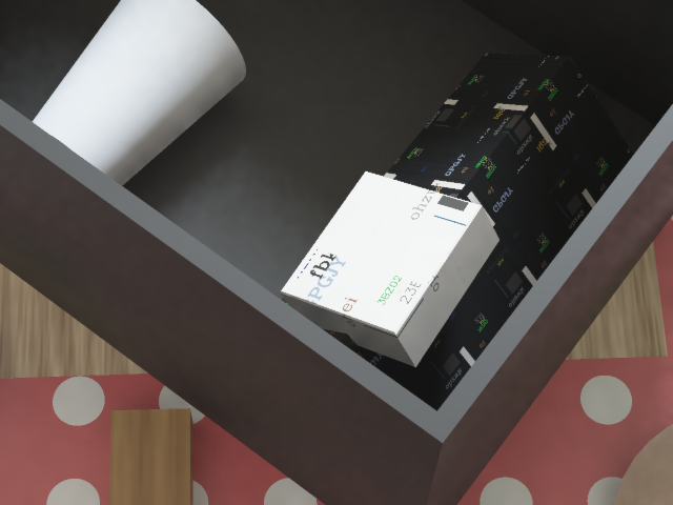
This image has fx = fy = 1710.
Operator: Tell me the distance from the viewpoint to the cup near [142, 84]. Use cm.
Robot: 90 cm.
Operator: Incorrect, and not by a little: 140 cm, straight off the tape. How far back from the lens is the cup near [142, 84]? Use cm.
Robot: 140 cm.
